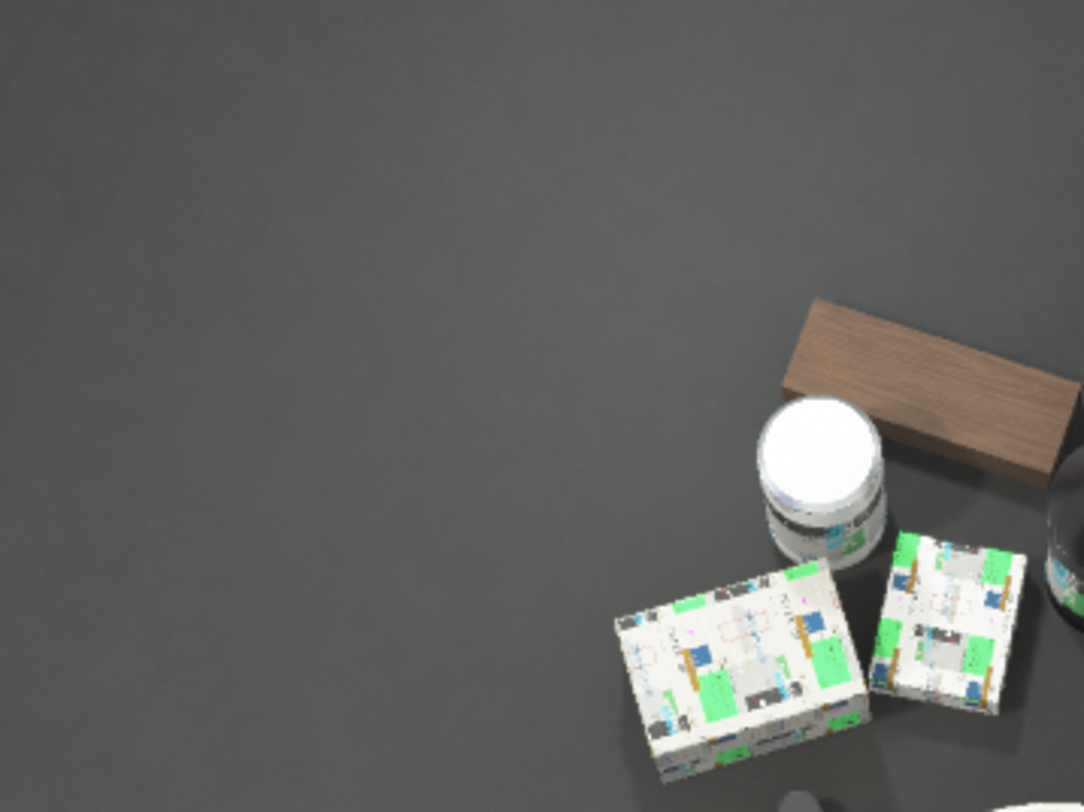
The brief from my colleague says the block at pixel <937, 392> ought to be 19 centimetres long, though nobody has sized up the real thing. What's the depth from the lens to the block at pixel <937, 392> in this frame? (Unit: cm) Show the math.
Physical span ≈ 15.9 cm
Opposite edges: (796, 350), (1067, 437)
Span in the image = √((1067 - 796)² + (437 - 350)²) = 285 px
Focal length ≈ 4120 px
Distance from the camera = focal length · physical span / span in the image = 4120 · 15.9 / 285 = 229.9 cm
